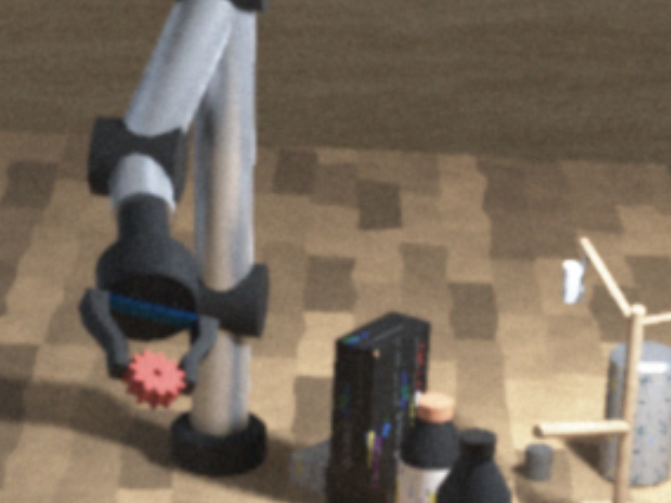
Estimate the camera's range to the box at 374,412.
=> 7.5 feet
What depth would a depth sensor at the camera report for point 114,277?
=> 6.9 feet
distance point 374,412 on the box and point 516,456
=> 0.8 feet
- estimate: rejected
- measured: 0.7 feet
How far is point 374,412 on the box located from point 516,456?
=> 0.7 feet
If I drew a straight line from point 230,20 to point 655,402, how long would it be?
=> 1.6 feet
